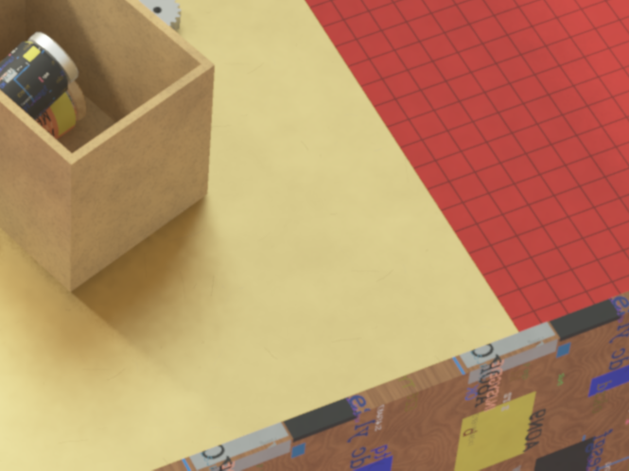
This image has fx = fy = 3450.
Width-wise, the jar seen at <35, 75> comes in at 0.08 m.
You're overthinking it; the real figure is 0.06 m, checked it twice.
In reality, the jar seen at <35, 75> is 0.06 m wide.
